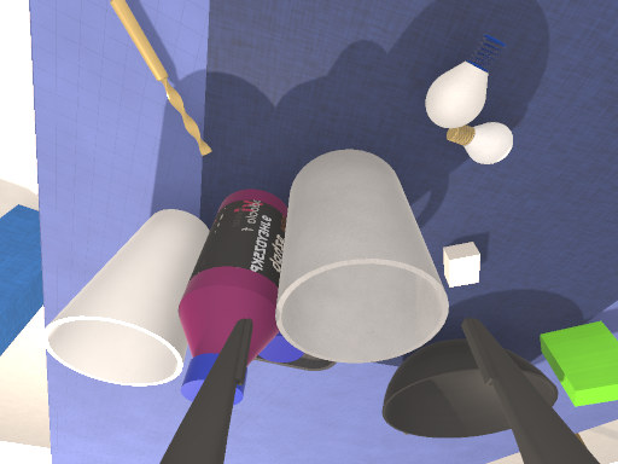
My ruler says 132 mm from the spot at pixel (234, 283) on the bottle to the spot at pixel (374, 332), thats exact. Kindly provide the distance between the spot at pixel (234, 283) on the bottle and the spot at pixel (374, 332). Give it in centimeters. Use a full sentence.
The spot at pixel (234, 283) on the bottle and the spot at pixel (374, 332) are 13.2 centimeters apart.

